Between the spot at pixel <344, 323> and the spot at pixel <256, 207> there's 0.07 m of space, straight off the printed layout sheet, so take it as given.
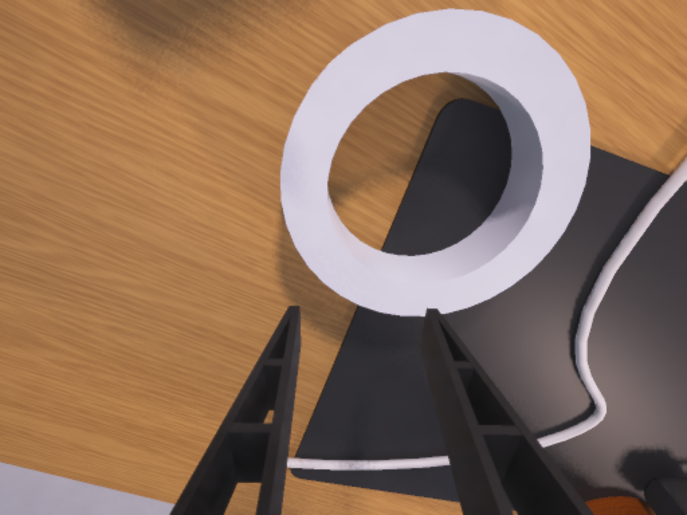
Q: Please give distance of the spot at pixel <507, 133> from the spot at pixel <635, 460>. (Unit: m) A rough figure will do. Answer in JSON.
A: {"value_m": 0.24}
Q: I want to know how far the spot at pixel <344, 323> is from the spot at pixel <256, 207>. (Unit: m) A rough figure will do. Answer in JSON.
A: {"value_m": 0.07}
